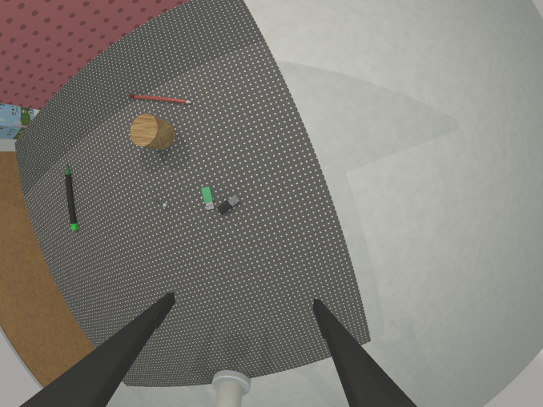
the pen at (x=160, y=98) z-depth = 0.331 meters
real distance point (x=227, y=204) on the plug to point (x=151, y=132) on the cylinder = 0.158 meters
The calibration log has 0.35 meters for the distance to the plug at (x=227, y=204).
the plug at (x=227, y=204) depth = 0.35 meters
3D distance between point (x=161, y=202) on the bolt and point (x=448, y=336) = 1.96 meters
